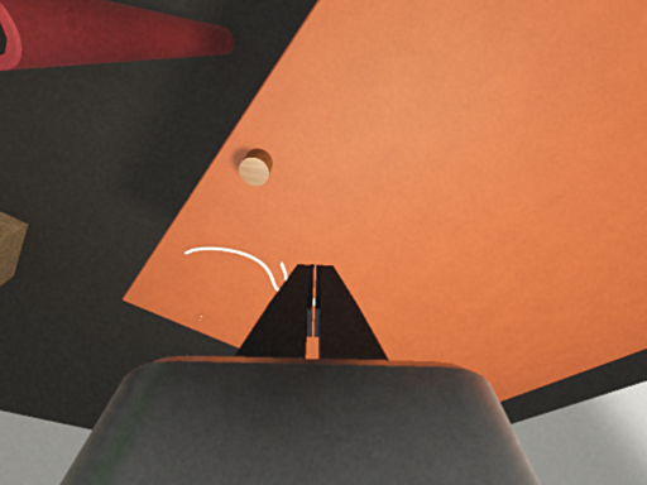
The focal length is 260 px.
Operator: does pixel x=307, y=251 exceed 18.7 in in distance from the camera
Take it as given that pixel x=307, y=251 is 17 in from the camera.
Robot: No.
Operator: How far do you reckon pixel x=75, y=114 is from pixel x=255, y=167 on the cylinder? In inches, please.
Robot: About 47.4 in.
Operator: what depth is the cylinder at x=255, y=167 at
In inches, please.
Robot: About 12.2 in.
